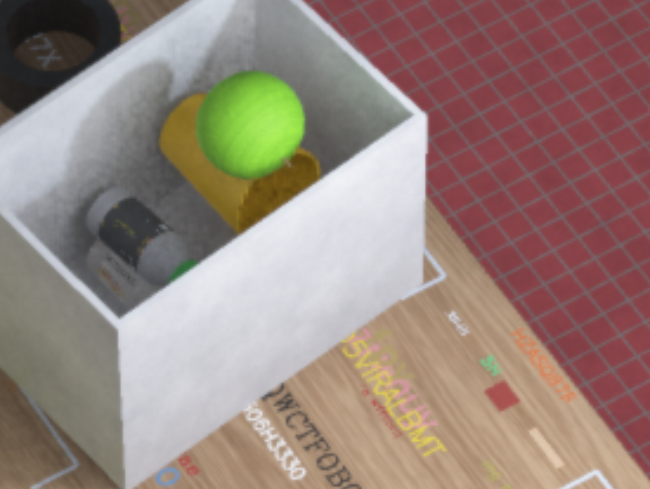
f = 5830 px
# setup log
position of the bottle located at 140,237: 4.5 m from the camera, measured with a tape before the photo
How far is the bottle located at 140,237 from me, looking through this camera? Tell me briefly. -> The bottle located at 140,237 is at a depth of 4.5 m.
